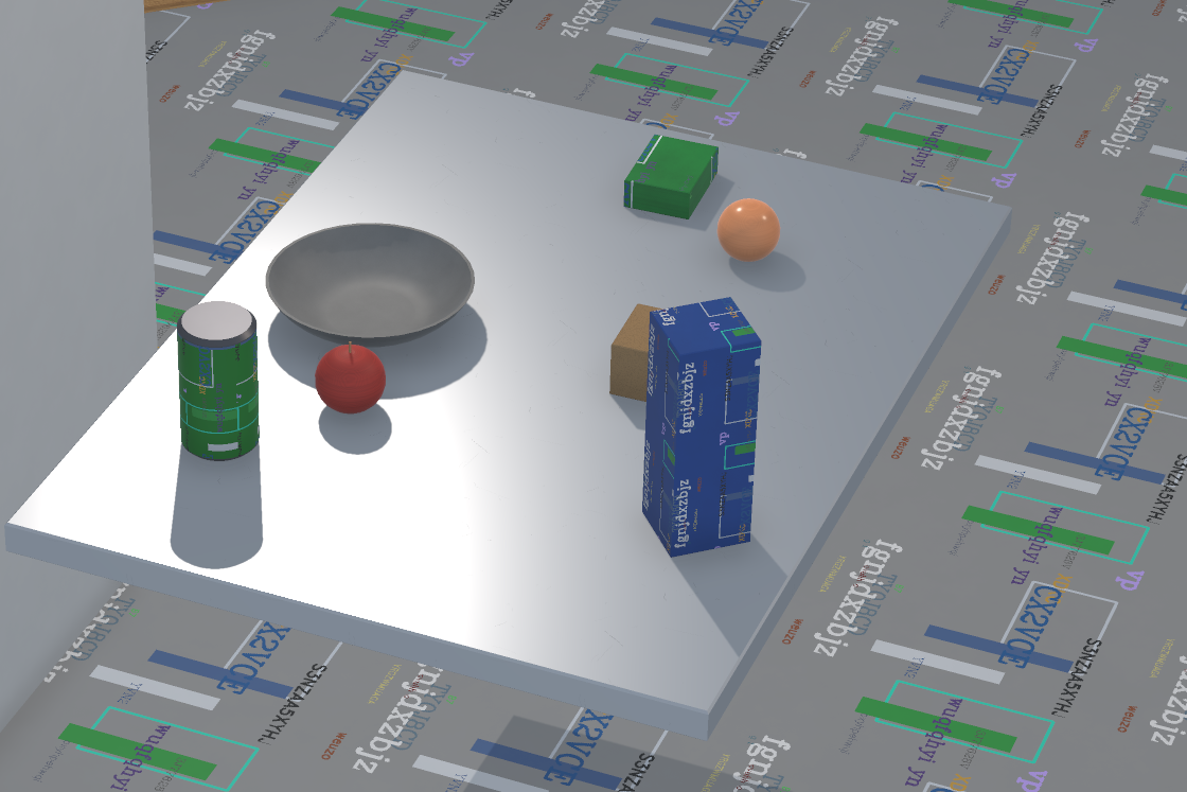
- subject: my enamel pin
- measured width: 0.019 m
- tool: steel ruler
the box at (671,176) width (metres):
0.07
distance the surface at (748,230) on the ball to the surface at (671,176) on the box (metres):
0.13
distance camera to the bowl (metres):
3.73
